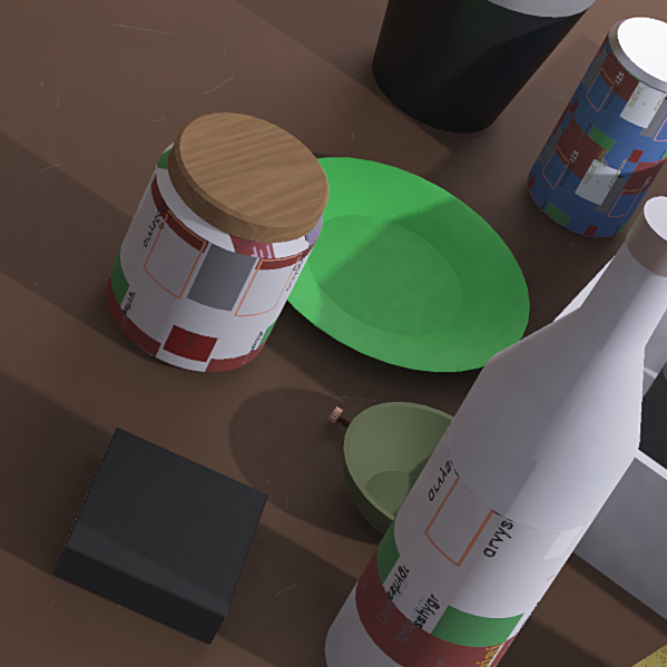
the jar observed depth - 1.285 m
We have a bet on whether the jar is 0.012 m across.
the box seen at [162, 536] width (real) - 0.08 m
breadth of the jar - 0.086 m
